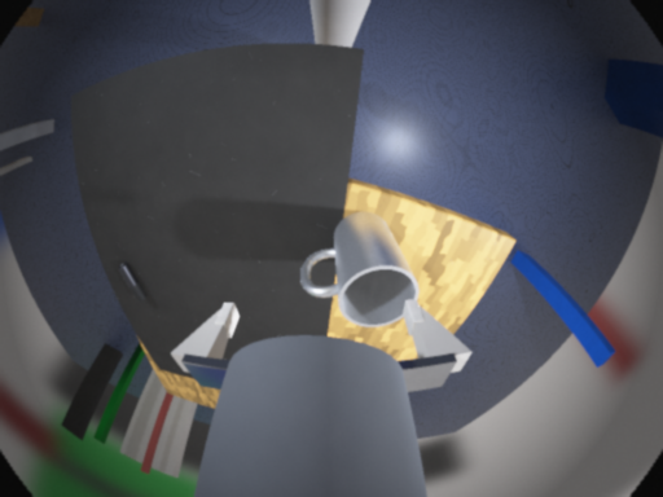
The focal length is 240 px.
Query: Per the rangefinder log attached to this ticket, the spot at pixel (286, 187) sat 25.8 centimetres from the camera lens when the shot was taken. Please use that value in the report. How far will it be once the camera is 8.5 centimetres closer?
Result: 17.3 centimetres
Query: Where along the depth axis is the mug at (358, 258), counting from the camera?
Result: approx. 19.8 centimetres
